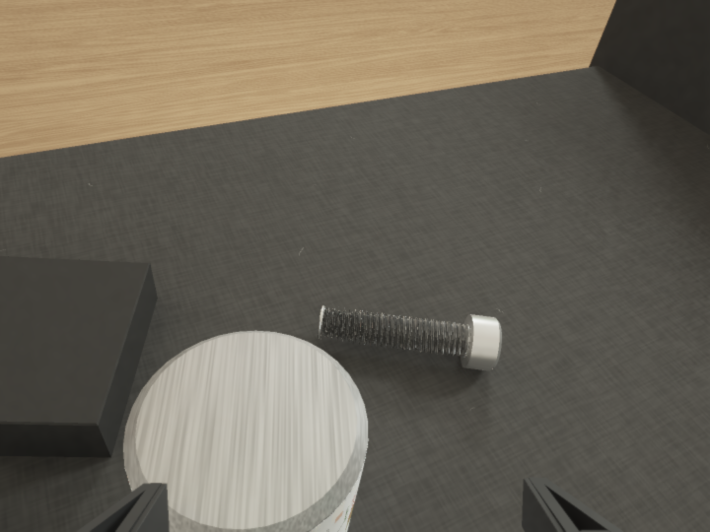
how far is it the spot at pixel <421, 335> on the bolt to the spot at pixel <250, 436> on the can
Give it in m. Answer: The vector from the spot at pixel <421, 335> on the bolt to the spot at pixel <250, 436> on the can has a length of 0.165 m.
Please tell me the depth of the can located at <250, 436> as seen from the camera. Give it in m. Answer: The can located at <250, 436> is at a depth of 0.167 m.
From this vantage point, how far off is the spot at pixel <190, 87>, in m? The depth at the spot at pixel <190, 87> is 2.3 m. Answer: The distance from the camera to the spot at pixel <190, 87> is 2.3 m.
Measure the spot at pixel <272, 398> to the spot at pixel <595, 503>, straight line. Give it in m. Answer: Going straight from the spot at pixel <272, 398> to the spot at pixel <595, 503> covers 0.191 m.
